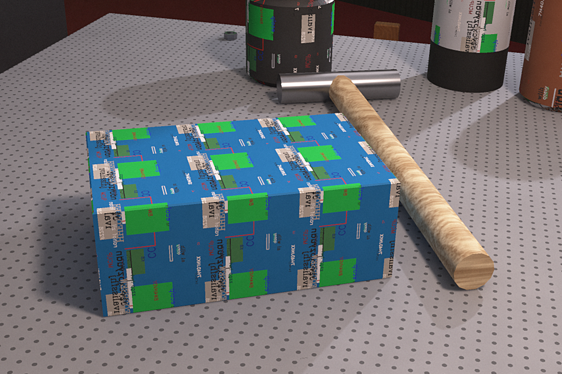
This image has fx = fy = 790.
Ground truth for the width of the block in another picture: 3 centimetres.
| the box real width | 16.4 centimetres |
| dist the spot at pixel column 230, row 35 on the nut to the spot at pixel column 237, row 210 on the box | 49.8 centimetres |
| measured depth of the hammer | 52.3 centimetres |
